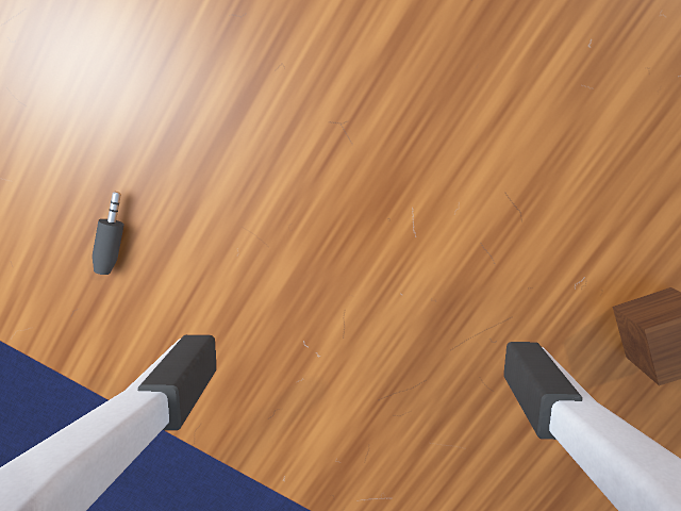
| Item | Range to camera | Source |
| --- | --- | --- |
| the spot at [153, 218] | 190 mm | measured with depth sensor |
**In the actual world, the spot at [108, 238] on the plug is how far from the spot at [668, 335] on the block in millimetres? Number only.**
203

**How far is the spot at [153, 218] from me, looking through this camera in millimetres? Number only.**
190

